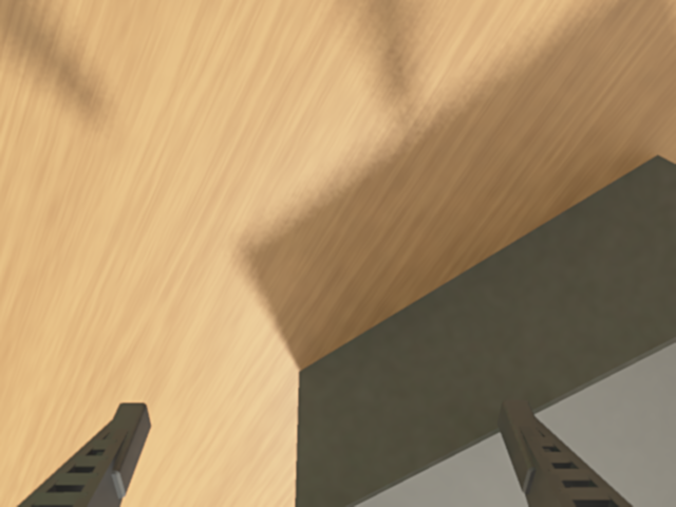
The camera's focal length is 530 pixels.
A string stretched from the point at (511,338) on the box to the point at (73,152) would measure 0.152 m.
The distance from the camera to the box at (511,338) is 0.16 m.
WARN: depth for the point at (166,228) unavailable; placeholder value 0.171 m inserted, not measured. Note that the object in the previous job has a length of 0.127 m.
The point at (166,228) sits 0.186 m from the camera.
